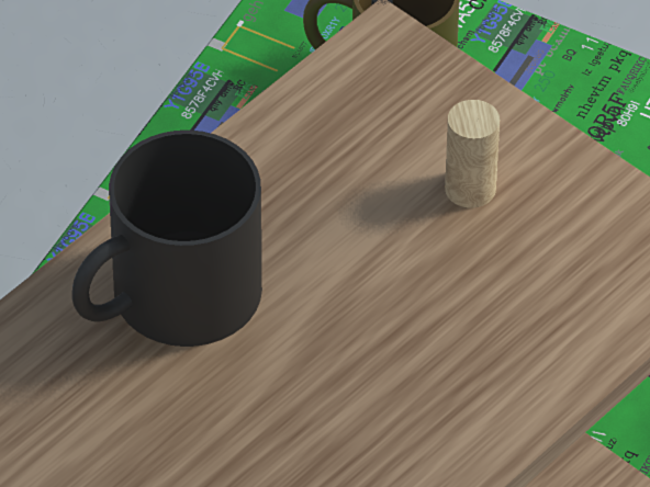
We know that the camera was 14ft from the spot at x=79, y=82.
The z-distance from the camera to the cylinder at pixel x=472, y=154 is 8ft.
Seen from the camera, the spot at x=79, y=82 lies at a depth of 14ft.
